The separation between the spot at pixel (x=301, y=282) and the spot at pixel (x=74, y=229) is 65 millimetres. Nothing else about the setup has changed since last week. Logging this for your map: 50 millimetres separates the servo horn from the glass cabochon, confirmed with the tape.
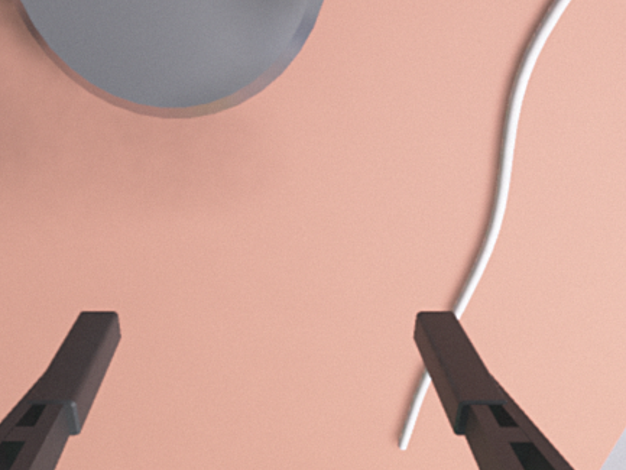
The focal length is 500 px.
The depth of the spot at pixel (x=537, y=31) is 117 millimetres.
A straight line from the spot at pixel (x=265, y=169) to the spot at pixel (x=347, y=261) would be 35 millimetres long.
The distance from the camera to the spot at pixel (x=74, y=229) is 134 millimetres.
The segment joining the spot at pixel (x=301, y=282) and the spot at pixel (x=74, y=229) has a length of 65 millimetres.
